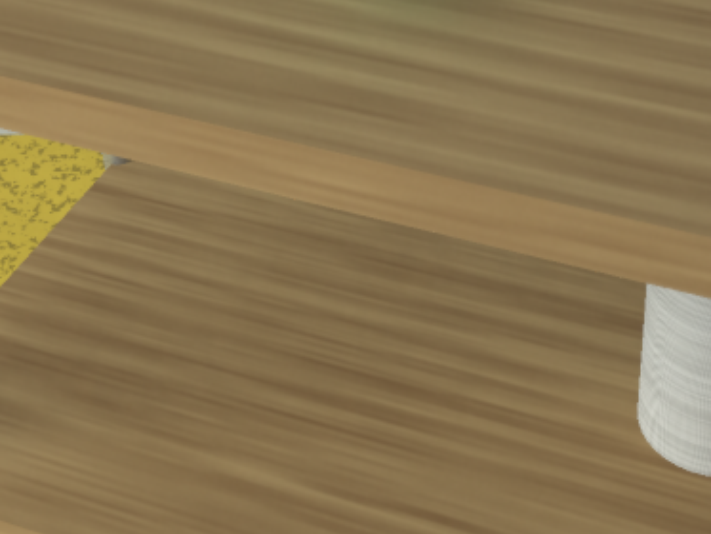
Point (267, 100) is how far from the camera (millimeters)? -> 366 mm.
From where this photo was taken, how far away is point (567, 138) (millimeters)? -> 349 mm.
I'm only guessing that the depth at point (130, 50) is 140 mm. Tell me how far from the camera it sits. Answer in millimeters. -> 384 mm.
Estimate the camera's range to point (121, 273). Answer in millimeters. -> 579 mm.
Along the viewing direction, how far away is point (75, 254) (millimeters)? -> 588 mm.
